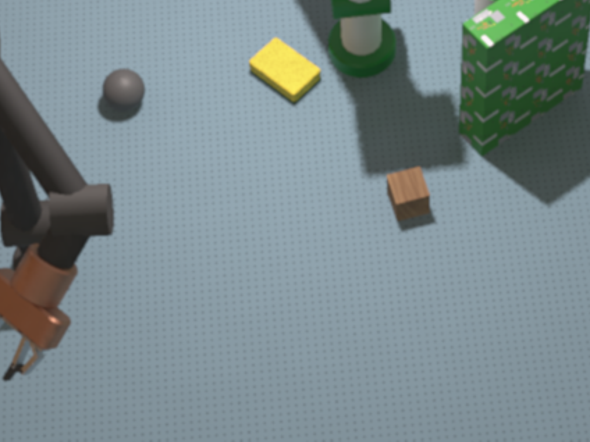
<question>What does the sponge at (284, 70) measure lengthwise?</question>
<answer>0.1 meters</answer>
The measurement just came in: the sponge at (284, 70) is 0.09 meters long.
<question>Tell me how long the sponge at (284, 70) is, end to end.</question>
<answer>0.09 meters</answer>
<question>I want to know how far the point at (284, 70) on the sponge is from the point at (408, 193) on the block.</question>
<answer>0.27 meters</answer>
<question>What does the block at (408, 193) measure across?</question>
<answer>0.05 meters</answer>
